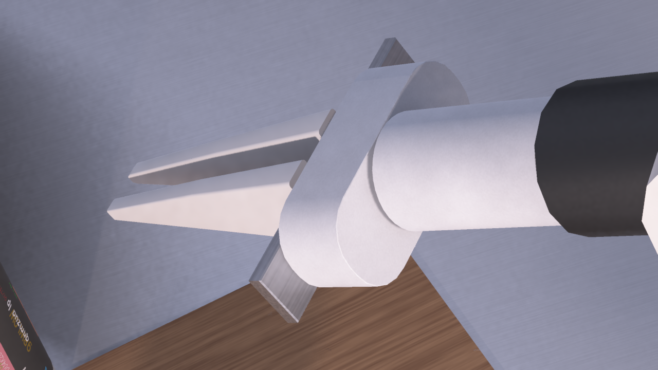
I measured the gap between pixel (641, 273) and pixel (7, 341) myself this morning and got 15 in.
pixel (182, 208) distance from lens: 33.6 in.
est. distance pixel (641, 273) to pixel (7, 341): 15 in.
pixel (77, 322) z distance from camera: 47.9 in.
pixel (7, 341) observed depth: 43.4 in.
